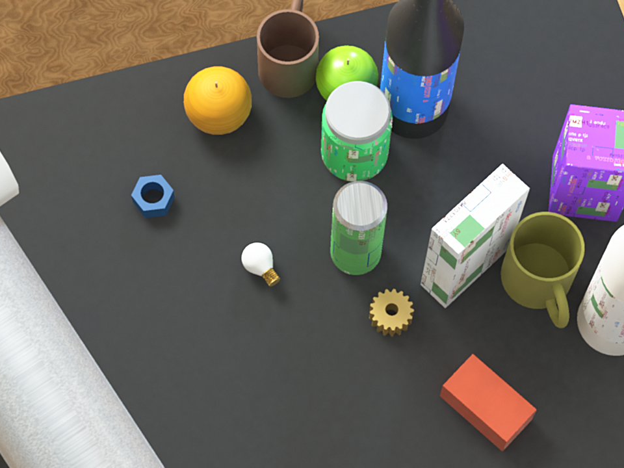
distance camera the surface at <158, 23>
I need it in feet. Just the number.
8.2
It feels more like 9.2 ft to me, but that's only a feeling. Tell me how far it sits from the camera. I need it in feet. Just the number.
8.2
